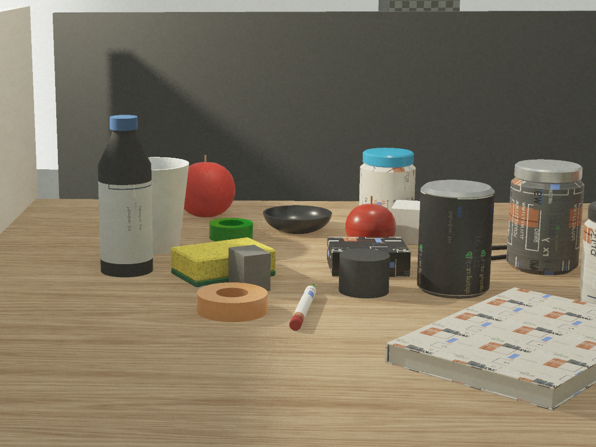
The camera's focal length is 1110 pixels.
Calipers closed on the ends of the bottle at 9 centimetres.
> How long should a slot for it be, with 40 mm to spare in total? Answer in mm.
130 mm
